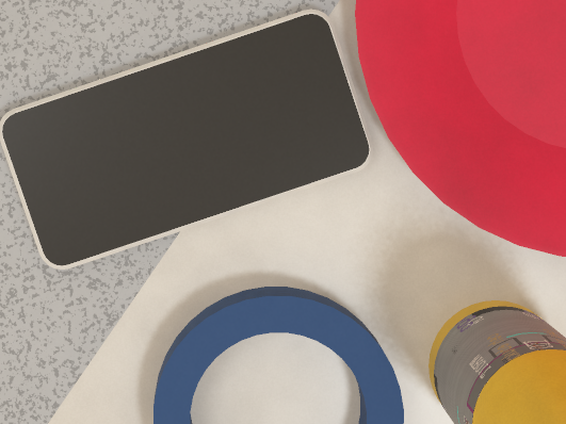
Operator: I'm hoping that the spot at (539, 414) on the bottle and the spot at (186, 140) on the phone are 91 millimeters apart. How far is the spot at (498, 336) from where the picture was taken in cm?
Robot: 60.8
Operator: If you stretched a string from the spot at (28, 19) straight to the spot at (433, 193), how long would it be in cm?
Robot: 19.4
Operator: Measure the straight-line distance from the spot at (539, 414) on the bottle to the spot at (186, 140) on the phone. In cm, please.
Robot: 20.2
